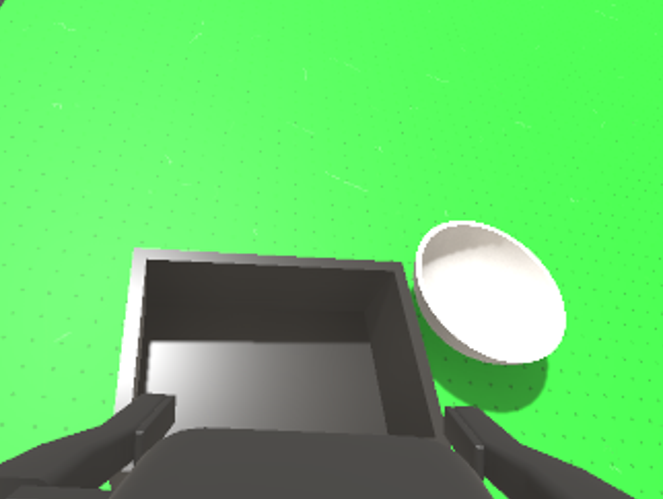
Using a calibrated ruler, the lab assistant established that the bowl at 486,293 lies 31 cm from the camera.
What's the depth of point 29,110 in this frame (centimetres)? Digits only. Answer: 28.9
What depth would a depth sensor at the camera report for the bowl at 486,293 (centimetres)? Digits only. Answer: 31
